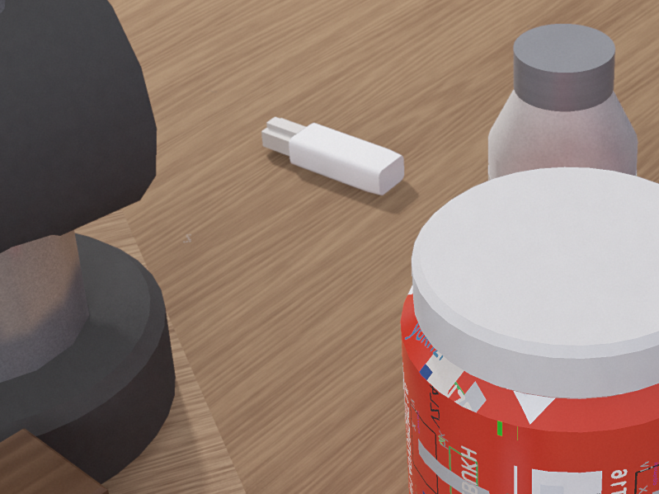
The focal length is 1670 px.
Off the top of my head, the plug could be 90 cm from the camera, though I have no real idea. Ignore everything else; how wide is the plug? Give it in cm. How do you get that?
Distance ~ 62.0 cm
Opposite edges: (325, 175), (340, 132)
Apparent size = sqrt((340 - 325)**2 + (175 - 132)**2) = 46 px
Real size = distance * apparent size / focal length = 62.0 * 46 / 1670 = 1.7 cm
